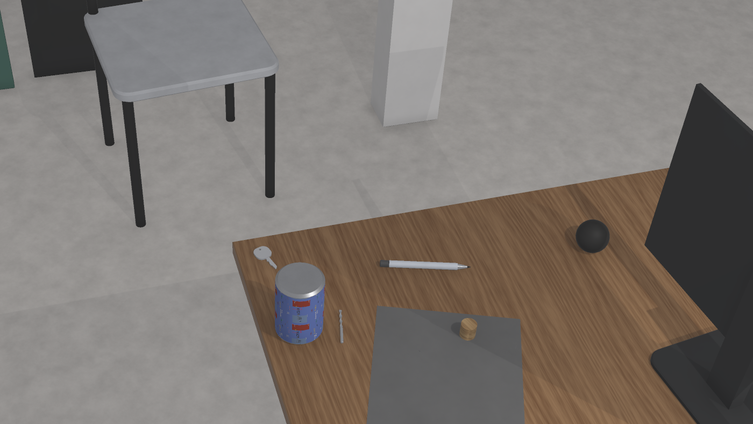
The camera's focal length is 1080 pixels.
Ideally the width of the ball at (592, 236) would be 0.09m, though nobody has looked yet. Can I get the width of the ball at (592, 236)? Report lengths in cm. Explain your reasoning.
Depth ≈ 181.1 cm
Opposite edges: (575, 236), (609, 236)
Size in pixels = 609 - 575 = 34 px
Real size = depth · size in pixels / focal length = 181.1 · 34 / 1080 = 5.7 cm
